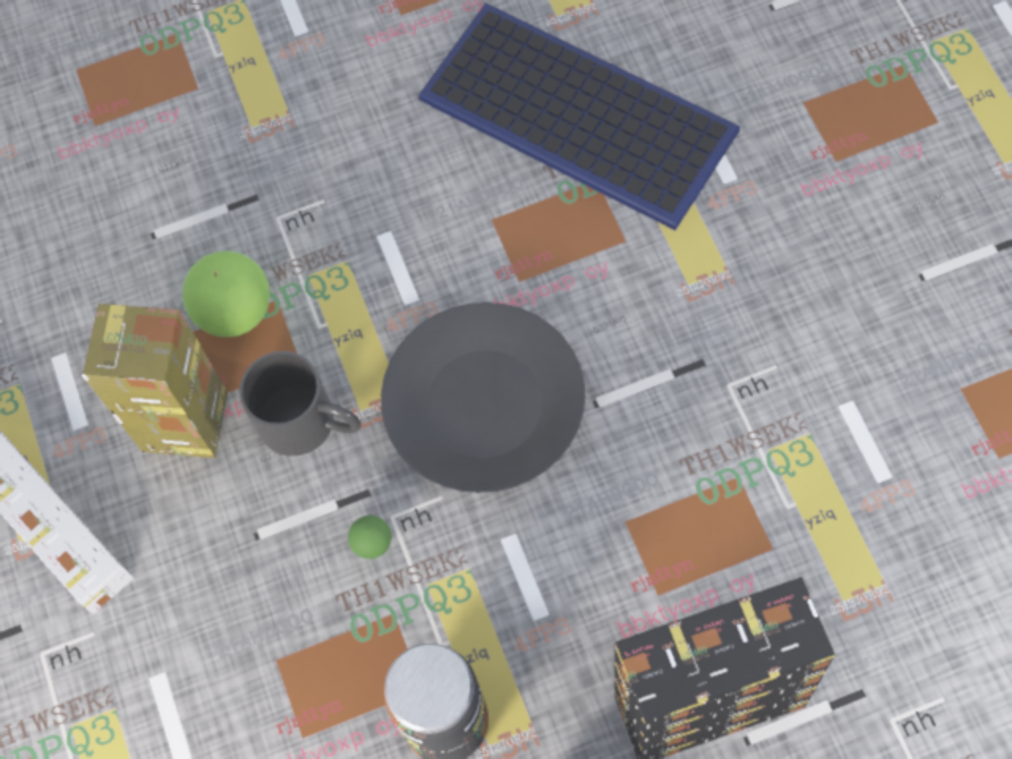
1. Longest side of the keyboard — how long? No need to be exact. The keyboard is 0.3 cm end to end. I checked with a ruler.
It looks closer to 0.3 m, so I'd double-check that 0.3 cm.
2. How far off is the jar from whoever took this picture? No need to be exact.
around 1.3 m
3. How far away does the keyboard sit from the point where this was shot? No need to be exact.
around 1.6 m
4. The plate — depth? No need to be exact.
around 1.5 m
